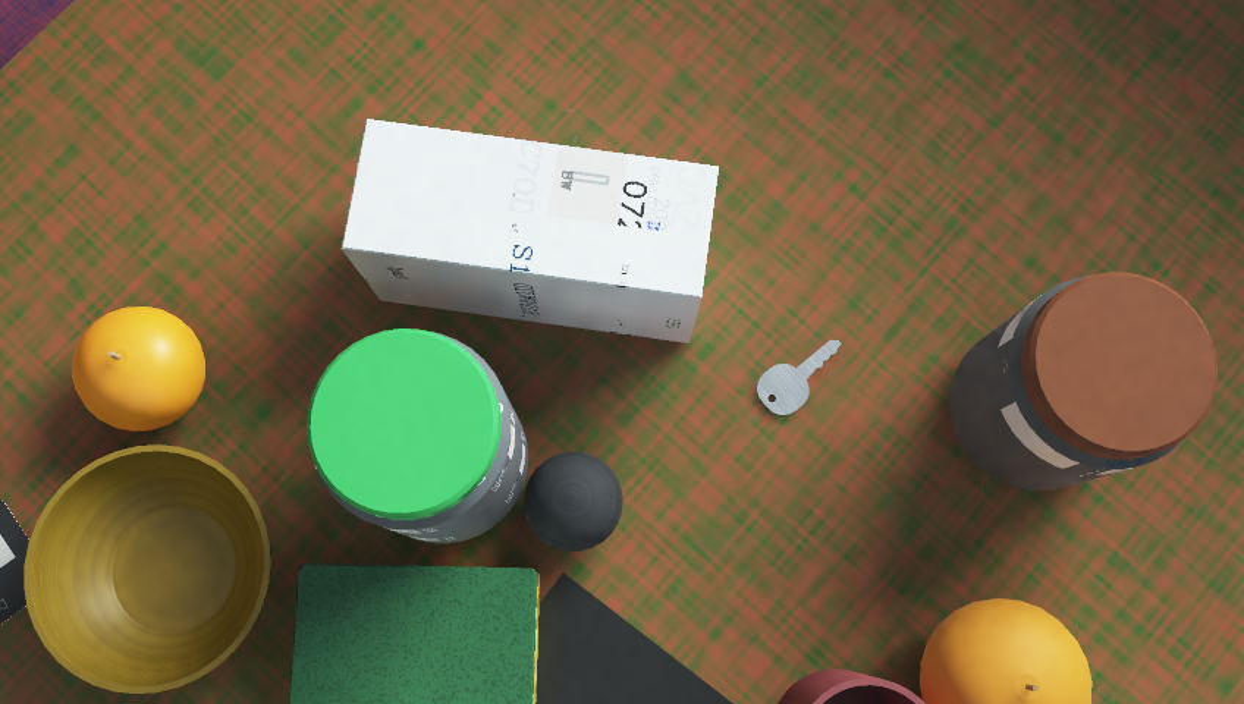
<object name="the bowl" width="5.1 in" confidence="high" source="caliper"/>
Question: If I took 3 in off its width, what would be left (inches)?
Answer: 2.1 in

